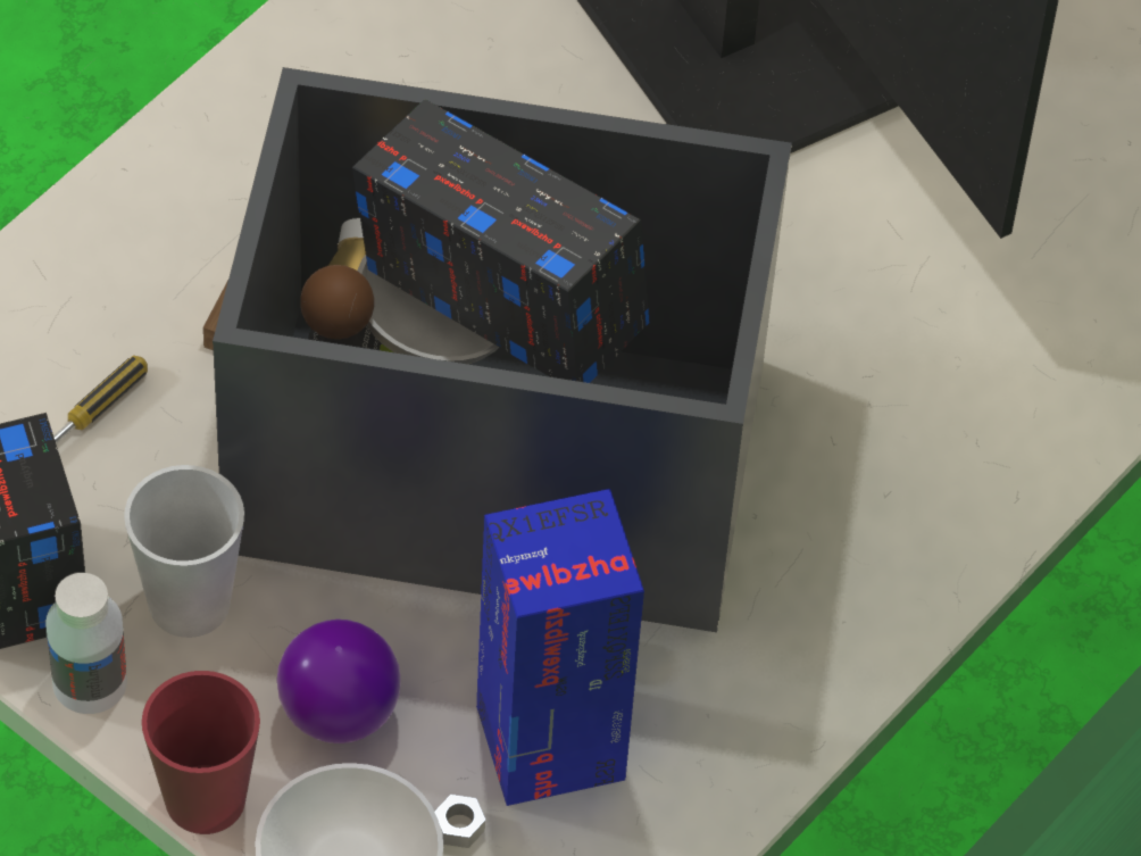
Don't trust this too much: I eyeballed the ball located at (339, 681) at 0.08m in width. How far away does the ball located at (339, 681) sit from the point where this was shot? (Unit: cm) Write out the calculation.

True size ≈ 7.1 cm
Edges: (277, 681), (400, 681)
Size in the image = 400 - 277 = 123 px
Focal length ≈ 4500 px
Distance from the camera = focal length × true size / size in the image = 4500 × 7.1 / 123 = 259.8 cm
